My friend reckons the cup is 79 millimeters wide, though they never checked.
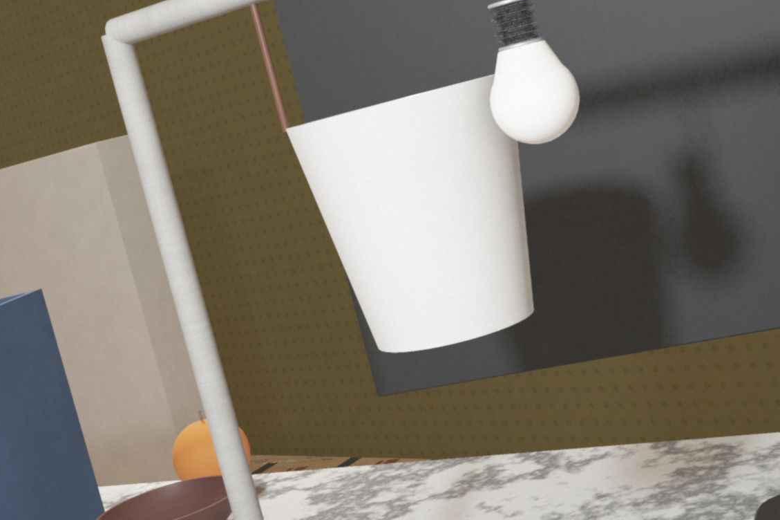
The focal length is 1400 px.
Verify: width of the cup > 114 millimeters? no
